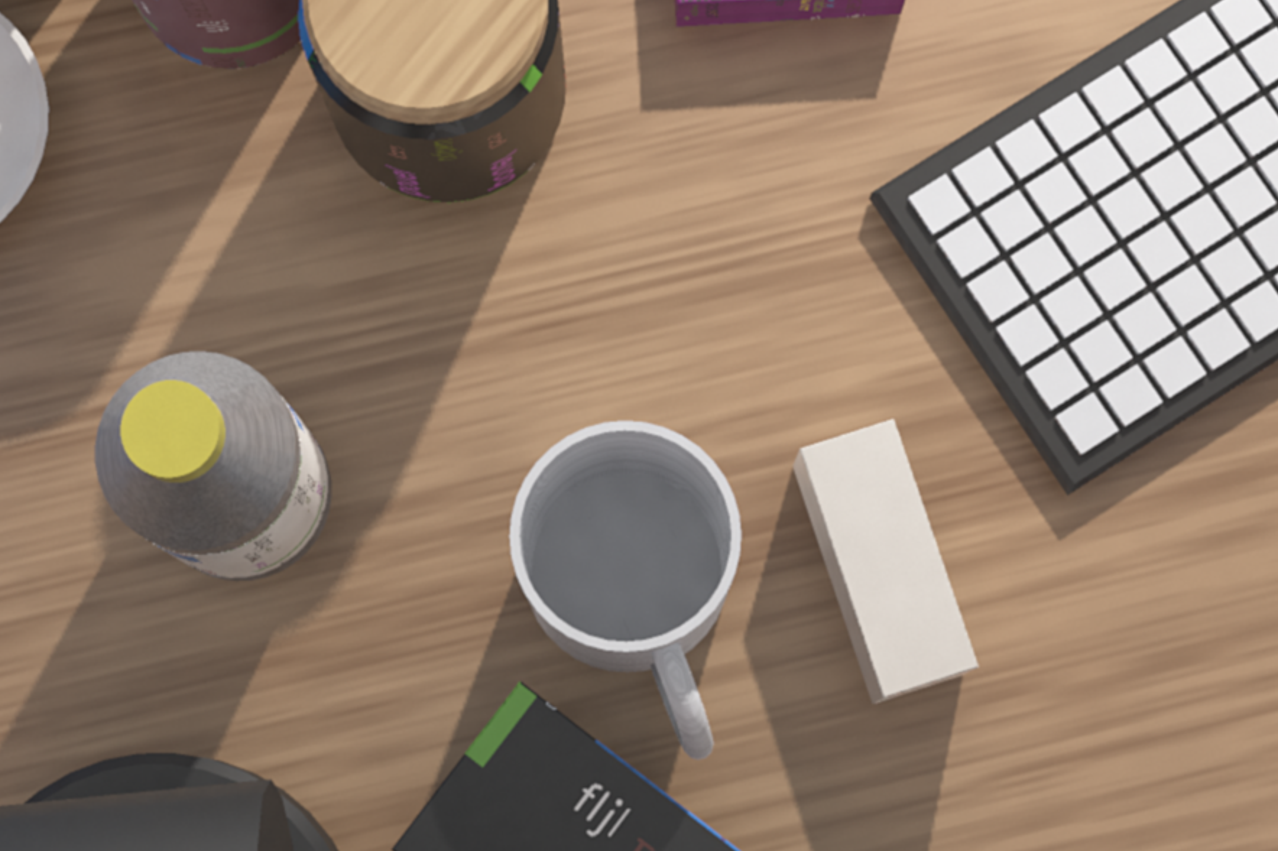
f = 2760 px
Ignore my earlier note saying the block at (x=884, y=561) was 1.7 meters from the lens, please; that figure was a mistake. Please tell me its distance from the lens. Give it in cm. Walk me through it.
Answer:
Actual size ≈ 3.8 cm
Edges: (832, 578), (936, 543)
Size in the image = √((936 - 832)² + (578 - 543)²) = 110 px
Depth = focal length × actual size / size in the image = 2760 × 3.8 / 110 = 95.3 cm
